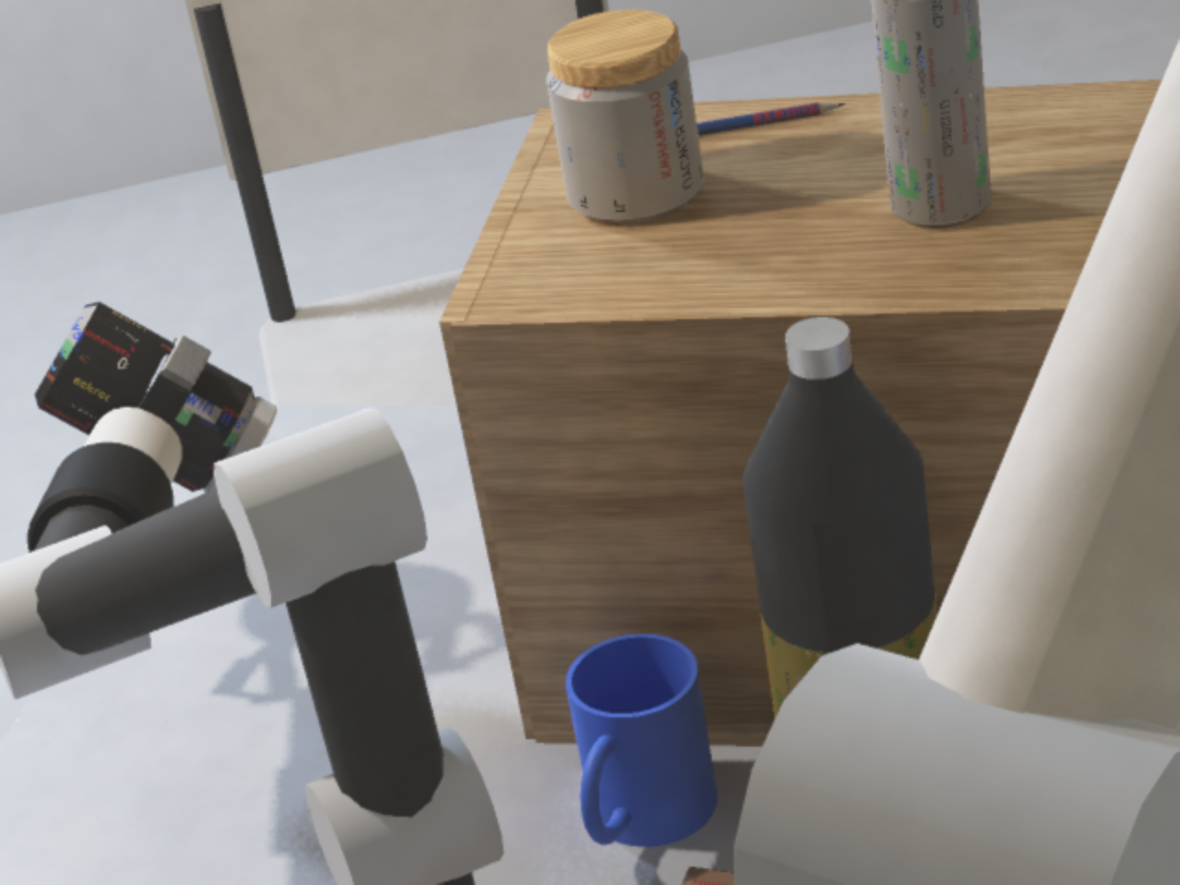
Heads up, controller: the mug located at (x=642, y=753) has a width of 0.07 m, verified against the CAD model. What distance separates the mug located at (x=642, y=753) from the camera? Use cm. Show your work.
Actual size ≈ 7.0 cm (given)
Edges: (577, 748), (707, 732)
Size in pixels = √((707 − 577)² + (748 − 732)²) = 131 px
Focal length ≈ 2480 px
Distance from the camera = focal length × actual size / size in pixels = 2480 × 7.0 / 131 = 132.5 cm
